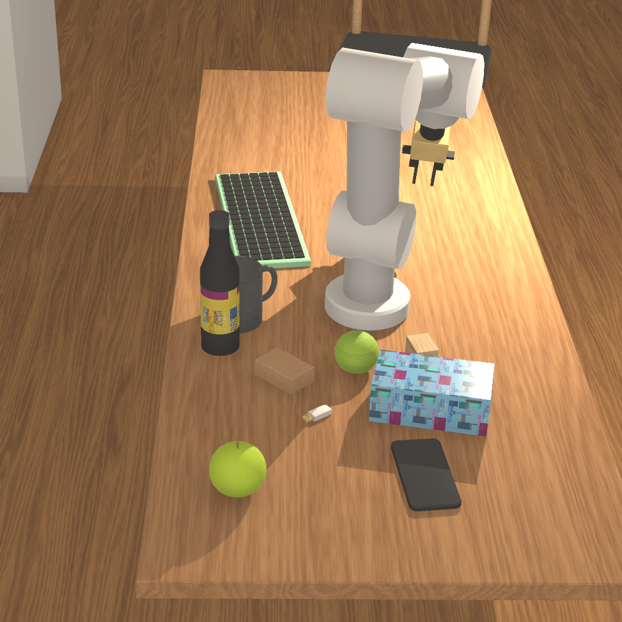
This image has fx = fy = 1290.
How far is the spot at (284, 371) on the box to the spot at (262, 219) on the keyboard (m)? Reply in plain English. Around 0.51 m, point to point.
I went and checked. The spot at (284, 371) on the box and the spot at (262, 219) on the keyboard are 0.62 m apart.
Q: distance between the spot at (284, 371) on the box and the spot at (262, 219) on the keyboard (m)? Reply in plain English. I'll go with the given 0.62 m.
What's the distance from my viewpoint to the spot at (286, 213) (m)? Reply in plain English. Depth: 2.88 m.
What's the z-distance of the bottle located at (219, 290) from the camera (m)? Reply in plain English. Depth: 2.35 m.
